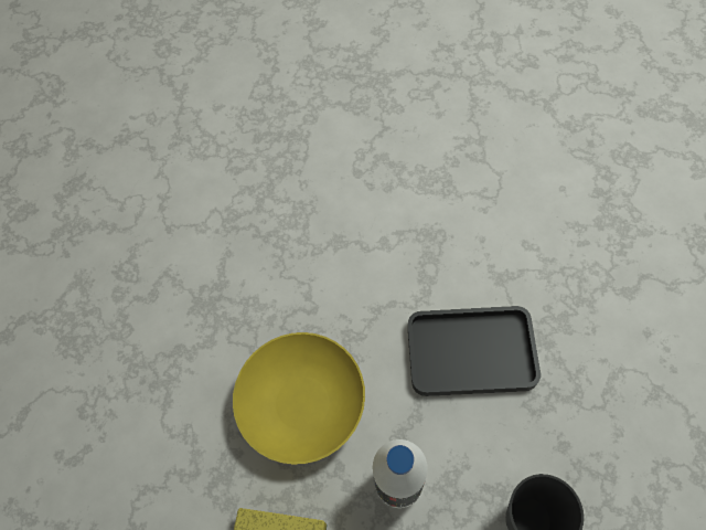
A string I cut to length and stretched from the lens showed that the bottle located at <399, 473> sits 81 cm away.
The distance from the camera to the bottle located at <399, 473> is 81 cm.
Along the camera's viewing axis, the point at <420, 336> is 111.7 cm out.
